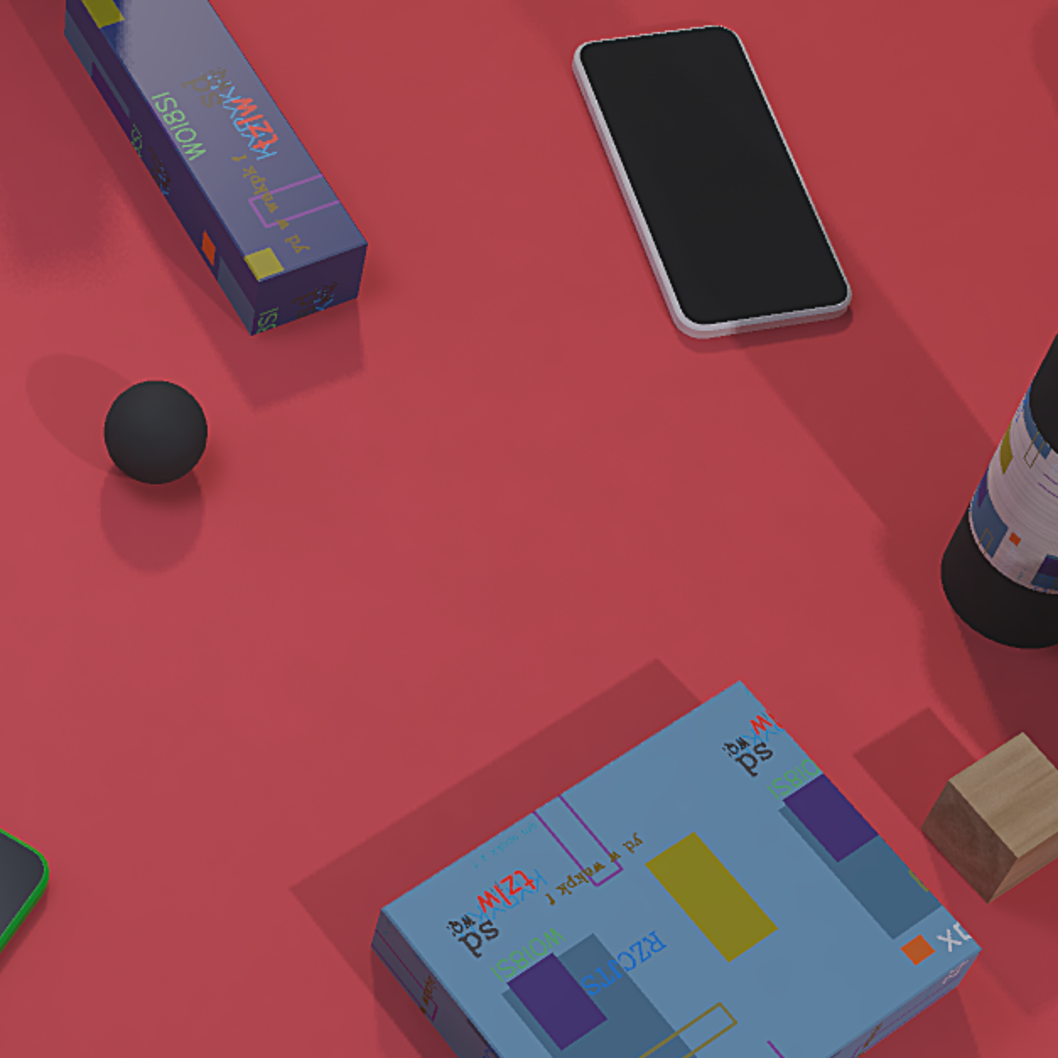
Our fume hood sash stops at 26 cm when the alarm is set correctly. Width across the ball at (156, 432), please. About 3.8 cm.
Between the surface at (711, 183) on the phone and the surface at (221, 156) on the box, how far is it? About 21.2 cm.
